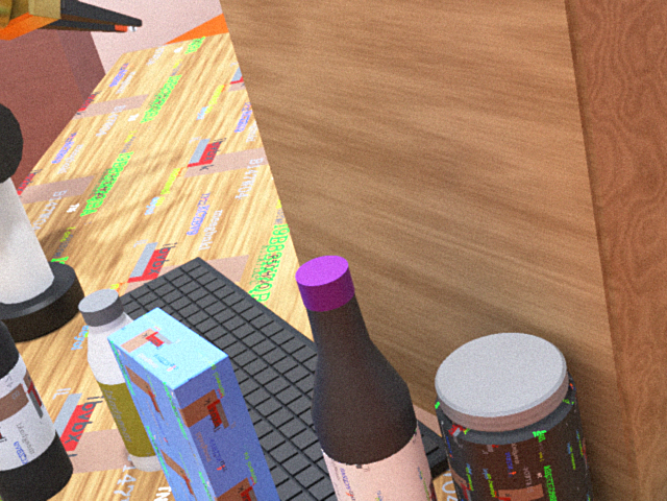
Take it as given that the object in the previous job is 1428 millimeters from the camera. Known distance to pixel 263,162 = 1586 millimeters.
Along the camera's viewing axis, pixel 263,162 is 1586 millimeters out.
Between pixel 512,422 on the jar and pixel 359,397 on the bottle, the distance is 107 millimeters.
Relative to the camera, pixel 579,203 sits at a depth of 708 millimeters.
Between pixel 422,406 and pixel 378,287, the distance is 130 millimeters.
